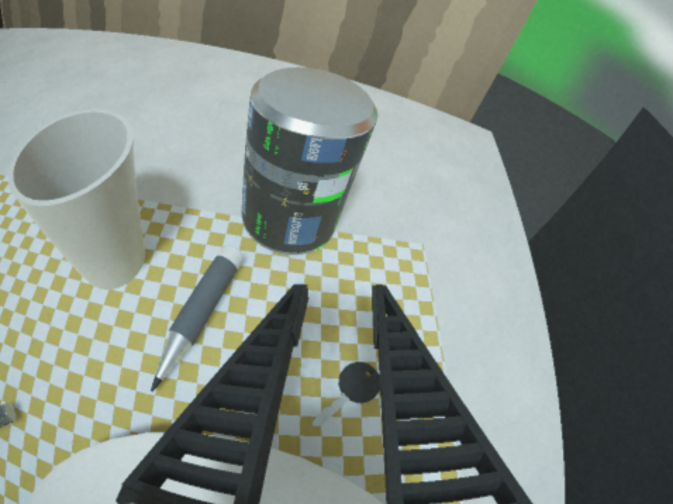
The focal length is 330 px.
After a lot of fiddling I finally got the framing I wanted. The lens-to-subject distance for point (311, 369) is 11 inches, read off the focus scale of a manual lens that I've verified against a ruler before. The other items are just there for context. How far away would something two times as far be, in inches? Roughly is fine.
22 inches
